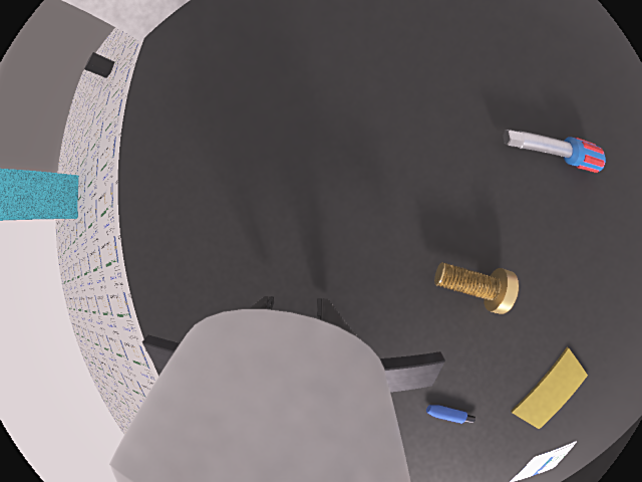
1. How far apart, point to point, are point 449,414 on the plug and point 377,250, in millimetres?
122 millimetres
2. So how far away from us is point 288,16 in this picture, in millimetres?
121 millimetres
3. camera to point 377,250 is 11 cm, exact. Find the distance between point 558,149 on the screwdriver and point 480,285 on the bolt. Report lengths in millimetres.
91 millimetres
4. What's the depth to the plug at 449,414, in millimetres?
95 millimetres
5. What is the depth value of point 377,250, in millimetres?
110 millimetres
